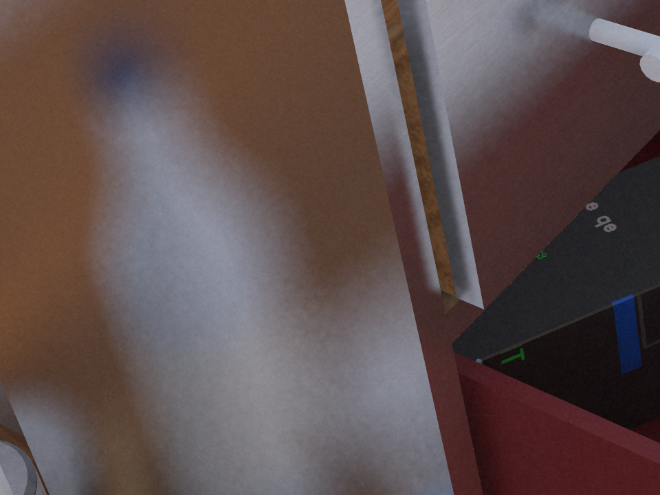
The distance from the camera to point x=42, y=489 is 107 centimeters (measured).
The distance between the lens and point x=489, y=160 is 64 centimeters.
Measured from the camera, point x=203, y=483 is 87 centimeters away.
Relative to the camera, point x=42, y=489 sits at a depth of 107 centimeters.
